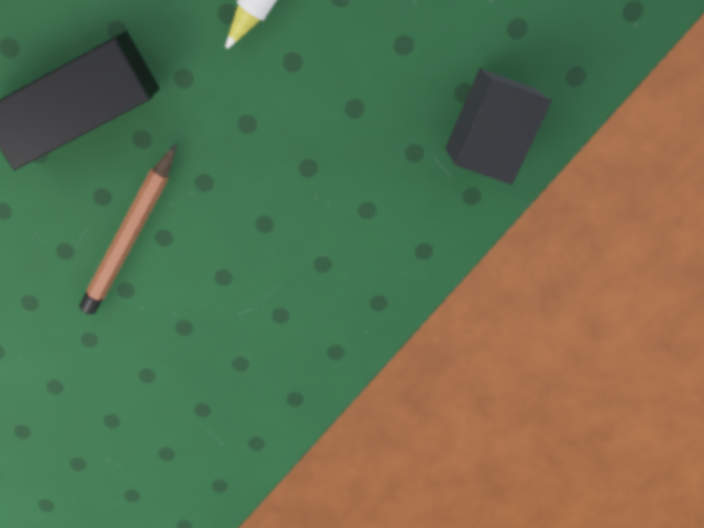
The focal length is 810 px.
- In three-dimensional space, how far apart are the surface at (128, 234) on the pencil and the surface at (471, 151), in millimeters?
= 153
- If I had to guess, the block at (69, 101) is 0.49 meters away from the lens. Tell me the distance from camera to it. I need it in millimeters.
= 313
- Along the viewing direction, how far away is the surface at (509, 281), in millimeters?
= 1331
